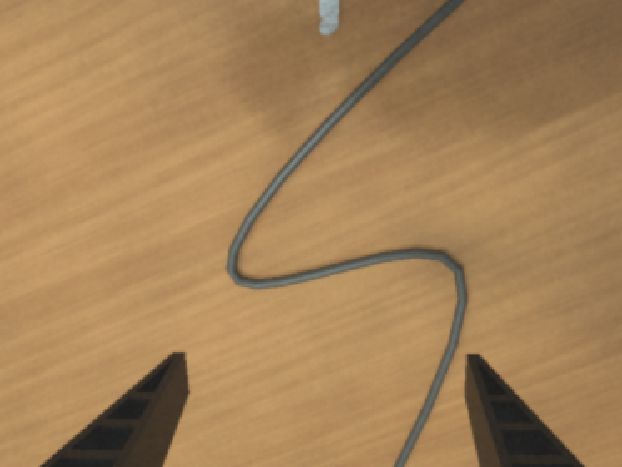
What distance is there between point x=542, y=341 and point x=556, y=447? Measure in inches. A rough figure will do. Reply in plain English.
Just about 7 inches.
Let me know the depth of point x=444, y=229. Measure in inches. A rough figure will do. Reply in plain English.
Around 10 inches.
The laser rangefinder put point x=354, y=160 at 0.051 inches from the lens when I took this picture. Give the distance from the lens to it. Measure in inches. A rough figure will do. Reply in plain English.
0.051 inches can't be right. It looks like about 10 inches.
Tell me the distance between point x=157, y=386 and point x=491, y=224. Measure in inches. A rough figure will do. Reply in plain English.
6 inches
